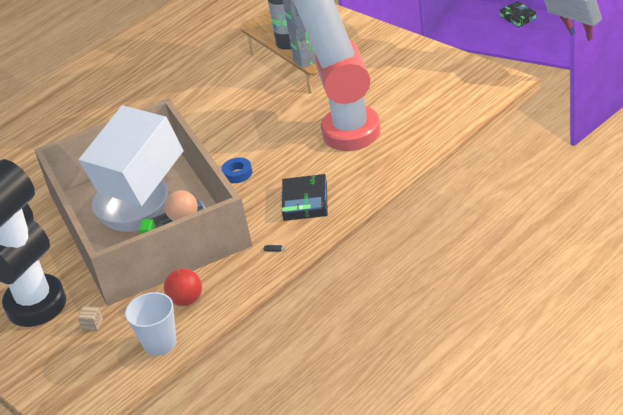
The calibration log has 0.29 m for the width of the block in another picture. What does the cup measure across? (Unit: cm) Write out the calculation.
Depth ≈ 214.9 cm
Opposite edges: (131, 326), (174, 322)
Size in pixels = √((174 − 131)² + (326 − 322)²) = 43 px
Focal length ≈ 1240 px
Actual size = depth × size in pixels / focal length = 214.9 × 43 / 1240 = 7.5 cm
